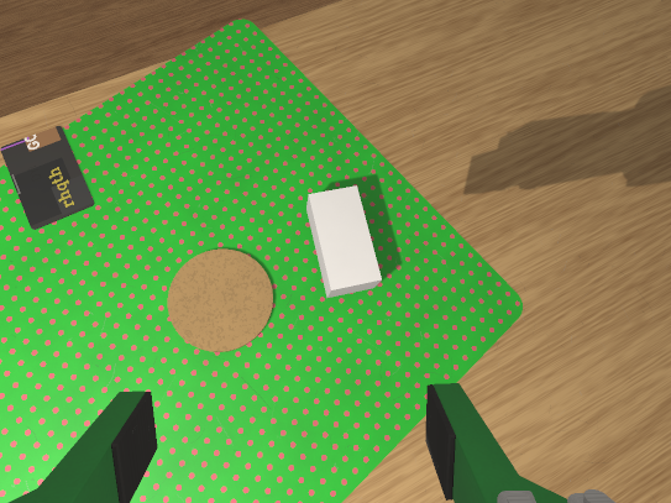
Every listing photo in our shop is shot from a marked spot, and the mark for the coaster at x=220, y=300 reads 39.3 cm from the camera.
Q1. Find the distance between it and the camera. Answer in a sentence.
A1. The depth of the coaster at x=220, y=300 is 39.3 cm.

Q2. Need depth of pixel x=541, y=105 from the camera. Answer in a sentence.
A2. The camera depth at pixel x=541, y=105 is 48.8 cm.

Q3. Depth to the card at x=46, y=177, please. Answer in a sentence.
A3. The depth of the card at x=46, y=177 is 40.8 cm.

